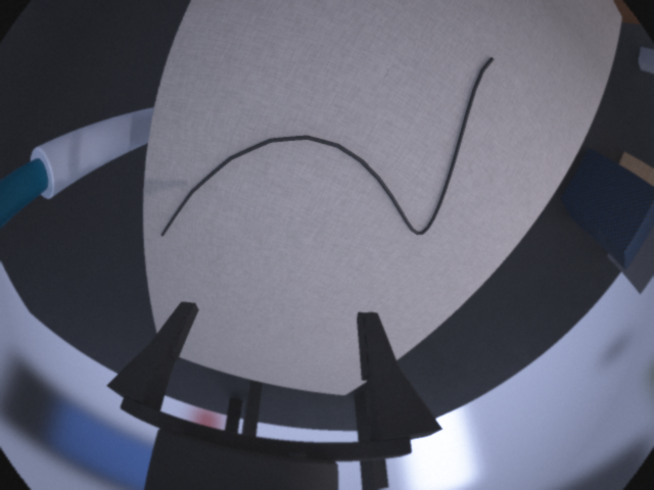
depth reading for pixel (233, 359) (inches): 17.7
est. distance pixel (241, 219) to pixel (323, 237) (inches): 3.8
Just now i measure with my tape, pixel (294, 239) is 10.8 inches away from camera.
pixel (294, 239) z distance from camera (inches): 10.8
